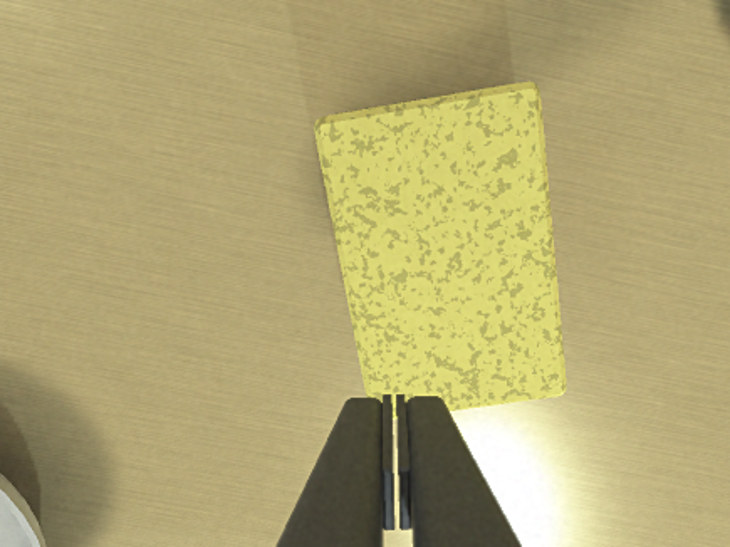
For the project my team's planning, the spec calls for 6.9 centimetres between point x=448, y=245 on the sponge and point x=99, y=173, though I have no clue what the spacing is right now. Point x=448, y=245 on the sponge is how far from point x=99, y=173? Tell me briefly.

Estimated: 12.8 centimetres.

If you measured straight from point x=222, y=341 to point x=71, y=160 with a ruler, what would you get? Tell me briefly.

Roughly 8.5 centimetres.

